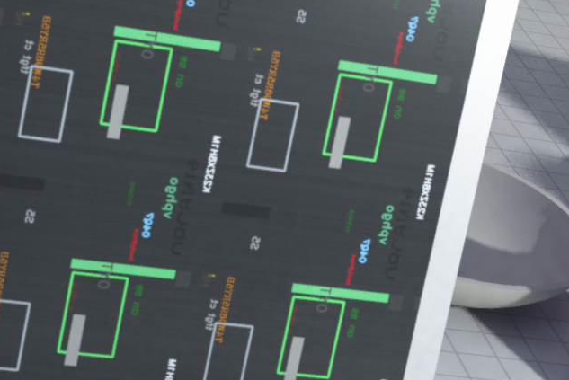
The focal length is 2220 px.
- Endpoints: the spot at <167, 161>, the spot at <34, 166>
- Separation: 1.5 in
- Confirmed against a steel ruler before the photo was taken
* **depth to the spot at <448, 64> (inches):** 25.5
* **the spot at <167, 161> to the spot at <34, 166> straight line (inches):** 1.5
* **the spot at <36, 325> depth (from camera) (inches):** 24.7
